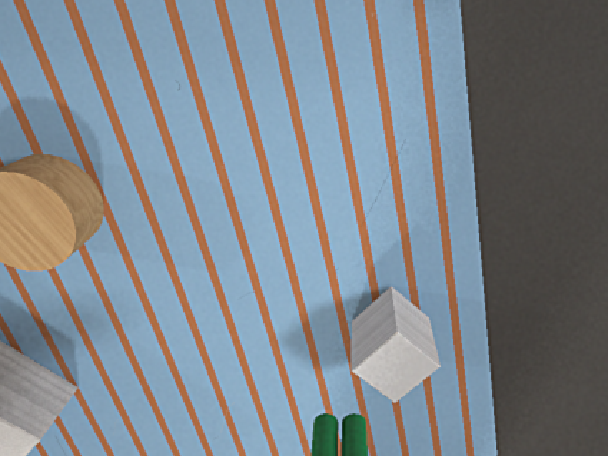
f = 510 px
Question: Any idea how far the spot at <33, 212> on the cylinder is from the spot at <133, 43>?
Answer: 6.8 centimetres

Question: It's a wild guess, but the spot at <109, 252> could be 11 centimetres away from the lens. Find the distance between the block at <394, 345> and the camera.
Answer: 18.5 centimetres

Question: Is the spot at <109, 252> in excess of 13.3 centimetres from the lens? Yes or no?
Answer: Yes

